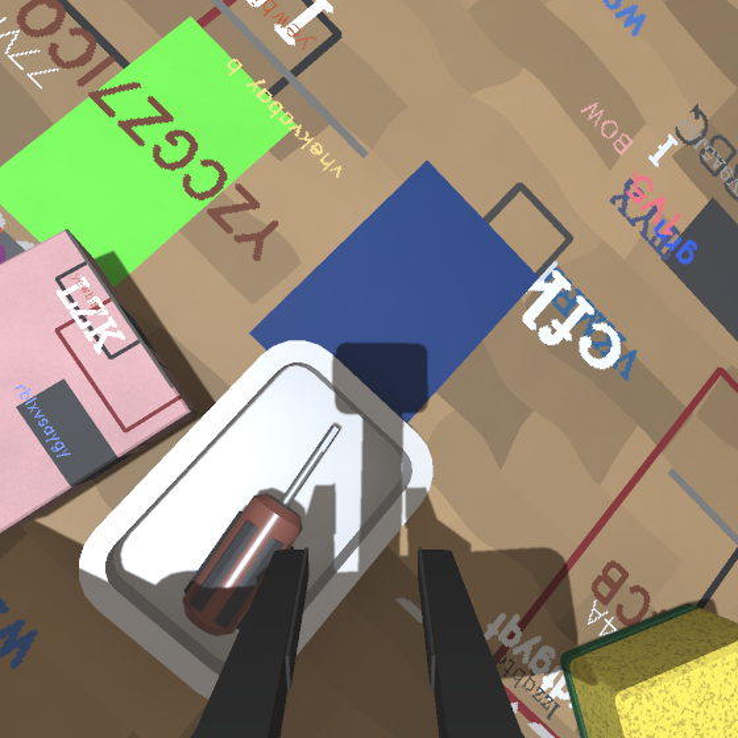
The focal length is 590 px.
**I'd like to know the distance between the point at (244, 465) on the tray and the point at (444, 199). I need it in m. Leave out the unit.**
0.135

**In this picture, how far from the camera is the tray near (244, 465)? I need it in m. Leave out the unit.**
0.219

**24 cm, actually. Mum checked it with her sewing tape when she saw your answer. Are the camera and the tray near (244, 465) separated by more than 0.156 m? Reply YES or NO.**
YES.

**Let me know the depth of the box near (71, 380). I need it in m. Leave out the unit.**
0.196

